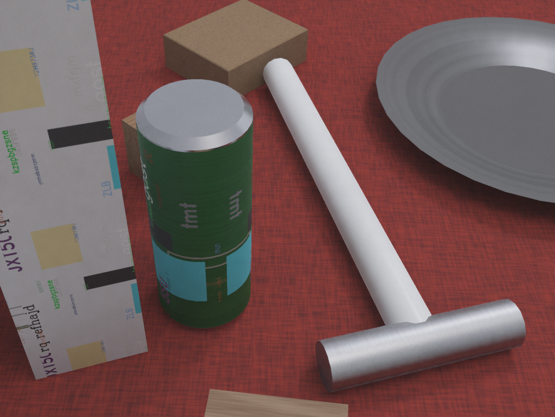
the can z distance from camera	31 centimetres.
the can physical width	5 centimetres.
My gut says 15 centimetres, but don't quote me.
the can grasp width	5 centimetres.
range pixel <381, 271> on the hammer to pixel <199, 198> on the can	13 centimetres.
